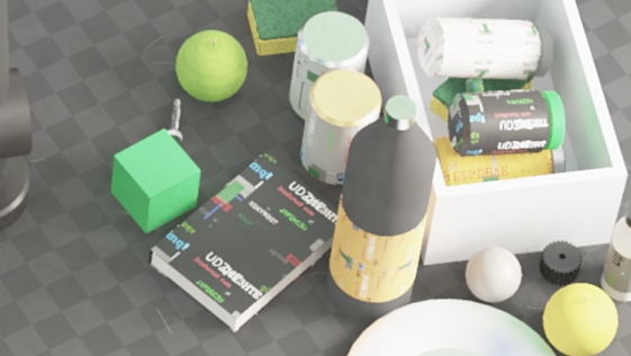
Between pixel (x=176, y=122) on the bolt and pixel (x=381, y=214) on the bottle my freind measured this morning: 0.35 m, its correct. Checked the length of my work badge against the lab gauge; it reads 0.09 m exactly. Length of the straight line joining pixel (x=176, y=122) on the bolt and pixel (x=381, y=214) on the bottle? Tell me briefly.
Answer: Straight line: 0.35 m.
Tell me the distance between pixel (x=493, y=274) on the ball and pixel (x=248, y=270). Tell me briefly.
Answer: It comes to 0.25 m.
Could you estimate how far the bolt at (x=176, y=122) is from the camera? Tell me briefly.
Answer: 4.64 m.
